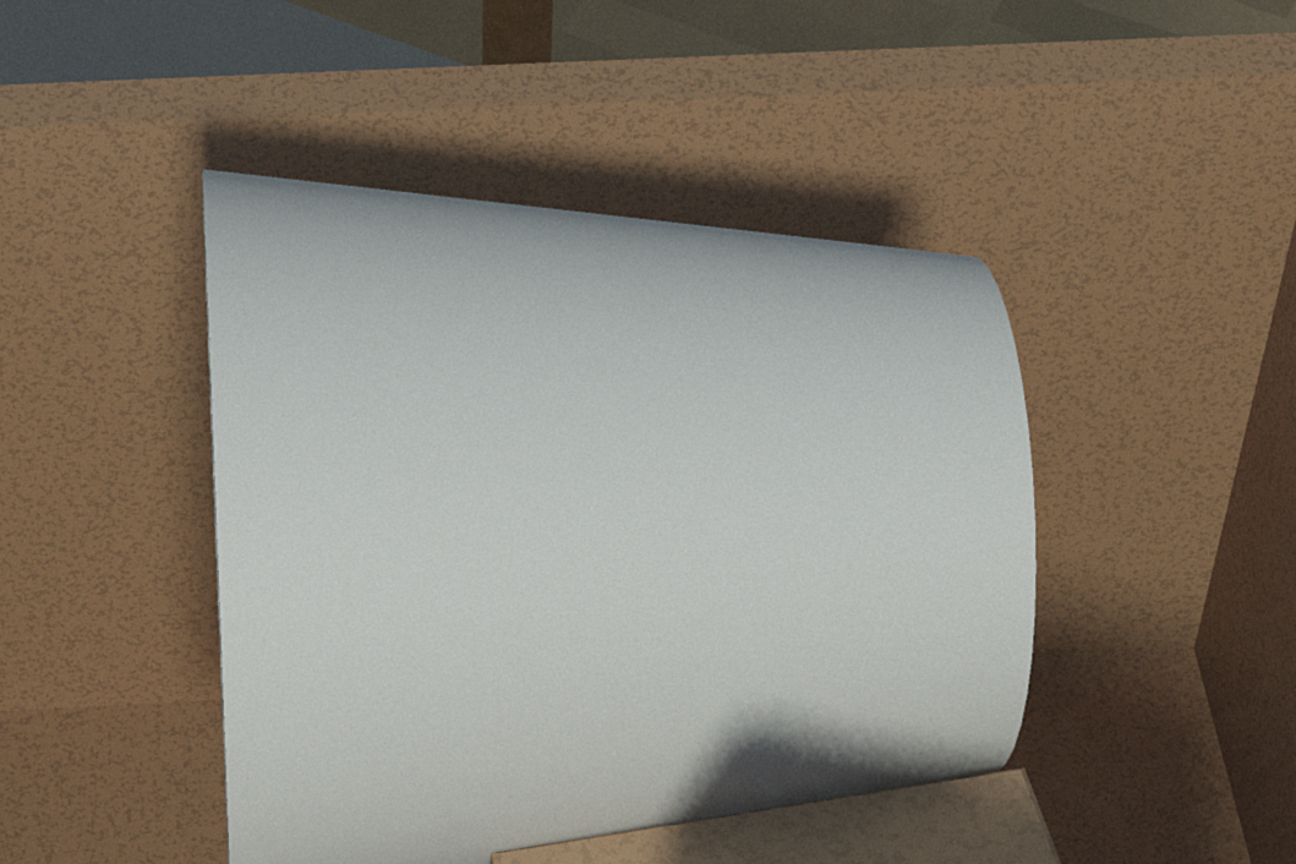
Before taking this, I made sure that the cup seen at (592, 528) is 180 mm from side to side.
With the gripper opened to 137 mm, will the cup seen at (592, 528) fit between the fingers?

No.

